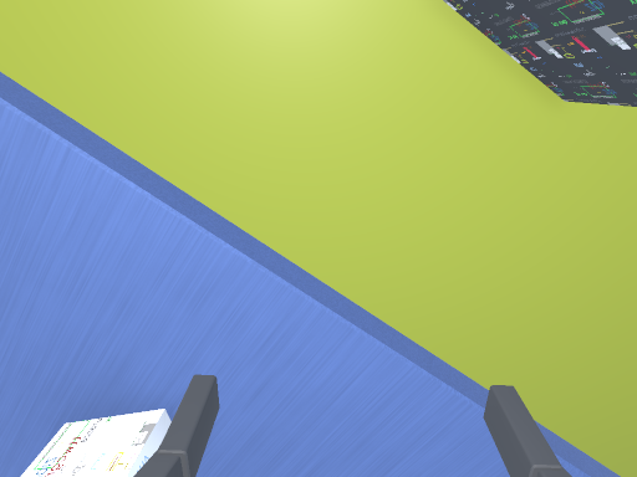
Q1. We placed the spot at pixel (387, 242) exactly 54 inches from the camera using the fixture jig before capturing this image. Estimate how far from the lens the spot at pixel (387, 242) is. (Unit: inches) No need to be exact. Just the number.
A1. 54

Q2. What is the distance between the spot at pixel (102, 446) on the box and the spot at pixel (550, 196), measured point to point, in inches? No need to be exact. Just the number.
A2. 53

